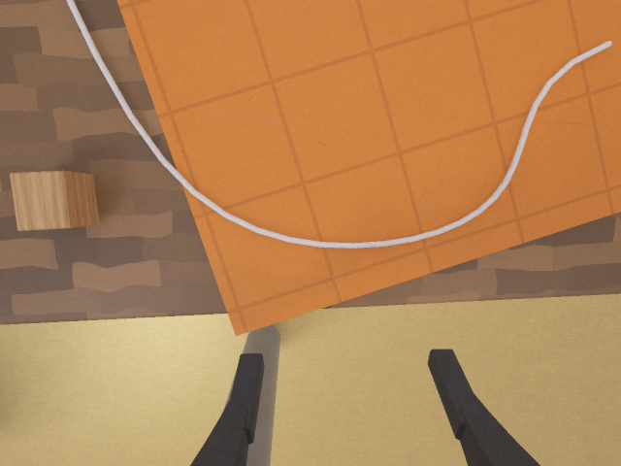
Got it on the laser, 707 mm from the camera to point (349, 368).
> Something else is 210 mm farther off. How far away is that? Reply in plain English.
It works out to 917 mm.
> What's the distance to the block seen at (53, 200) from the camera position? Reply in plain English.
Depth: 125 mm.
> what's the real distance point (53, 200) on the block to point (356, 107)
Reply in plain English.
It comes to 128 mm.
